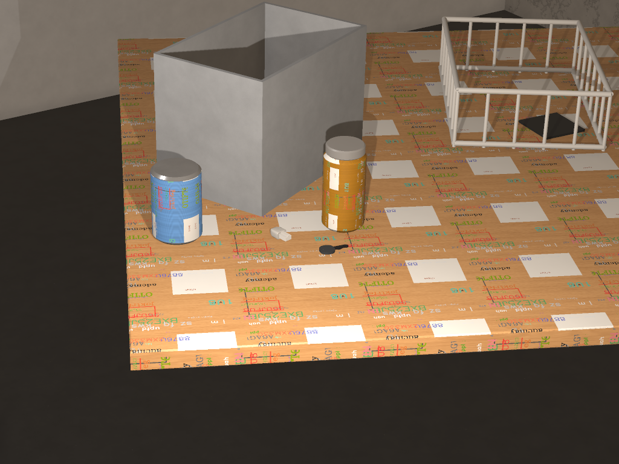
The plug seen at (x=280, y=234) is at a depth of 2.09 m.
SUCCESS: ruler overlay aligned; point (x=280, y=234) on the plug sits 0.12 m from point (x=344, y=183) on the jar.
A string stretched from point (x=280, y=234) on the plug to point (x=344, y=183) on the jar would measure 0.12 m.
